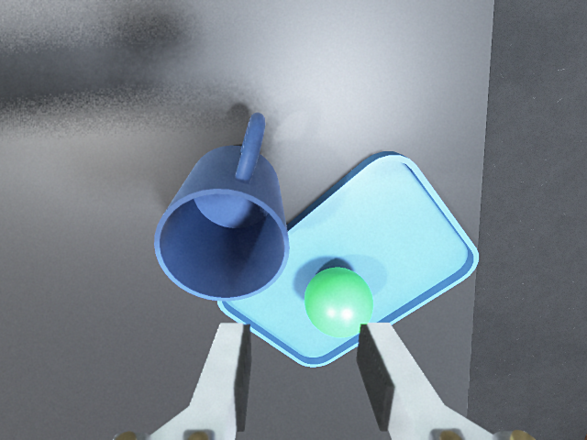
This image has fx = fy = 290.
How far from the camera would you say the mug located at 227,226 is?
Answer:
Approx. 27.4 cm
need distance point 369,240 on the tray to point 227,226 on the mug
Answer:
Approx. 14.4 cm
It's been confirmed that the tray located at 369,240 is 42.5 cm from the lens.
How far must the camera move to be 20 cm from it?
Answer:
22.5 cm
